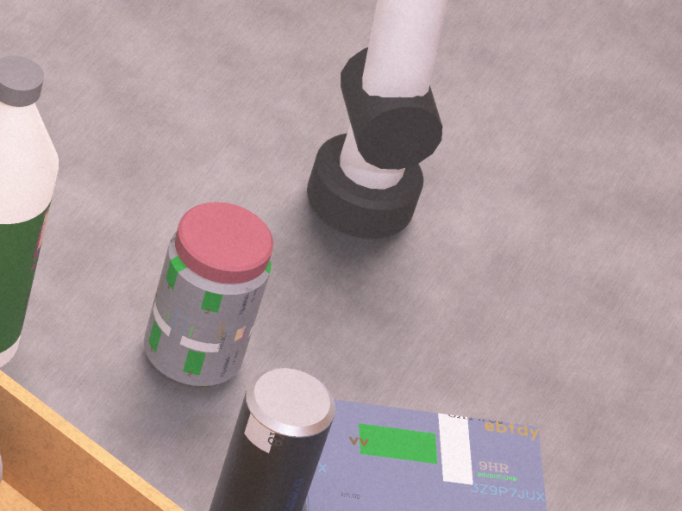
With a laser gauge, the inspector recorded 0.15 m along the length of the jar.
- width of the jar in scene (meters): 0.08
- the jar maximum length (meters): 0.15
